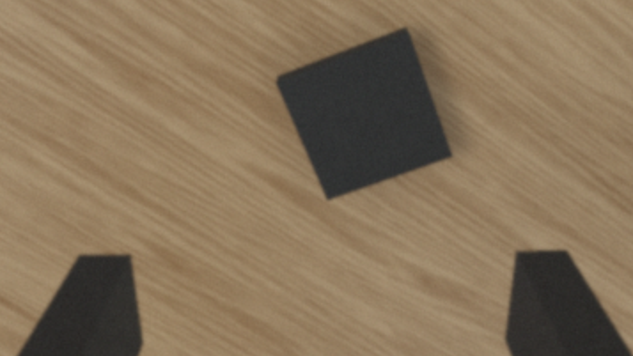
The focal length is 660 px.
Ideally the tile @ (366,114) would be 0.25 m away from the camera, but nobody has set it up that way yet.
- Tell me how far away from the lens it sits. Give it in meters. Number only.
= 0.227
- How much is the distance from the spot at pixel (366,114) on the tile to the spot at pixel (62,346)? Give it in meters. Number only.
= 0.153
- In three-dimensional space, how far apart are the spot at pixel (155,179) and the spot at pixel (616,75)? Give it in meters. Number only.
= 0.17
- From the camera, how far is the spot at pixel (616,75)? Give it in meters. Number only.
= 0.228
